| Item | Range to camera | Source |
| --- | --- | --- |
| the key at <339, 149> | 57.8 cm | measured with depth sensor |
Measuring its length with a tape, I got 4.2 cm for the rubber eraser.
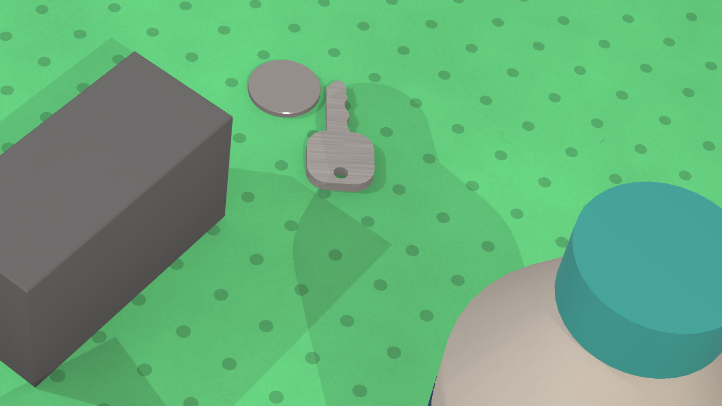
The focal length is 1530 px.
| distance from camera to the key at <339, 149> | 57.8 cm |
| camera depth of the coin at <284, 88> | 59.6 cm |
